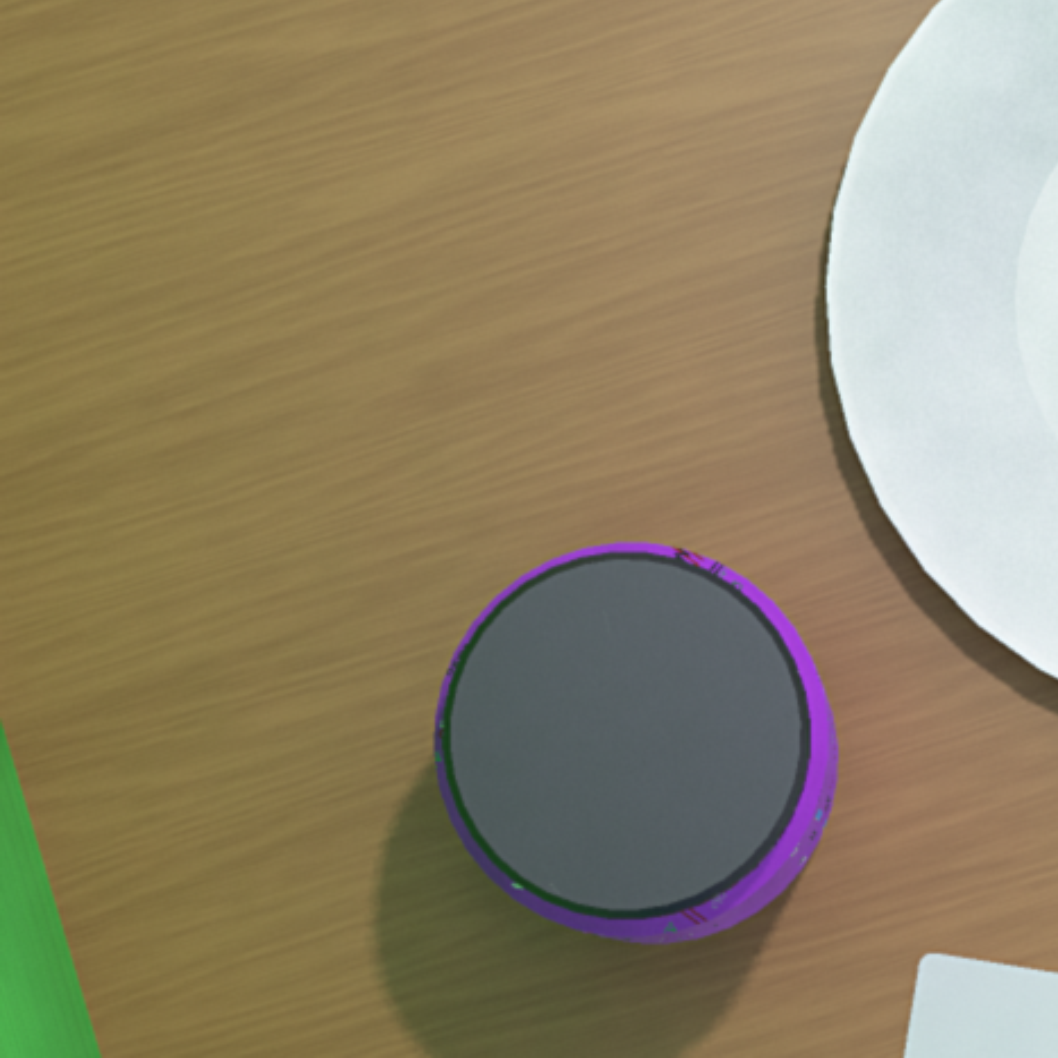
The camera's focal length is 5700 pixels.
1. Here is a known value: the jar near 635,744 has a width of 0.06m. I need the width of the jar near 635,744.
0.06m
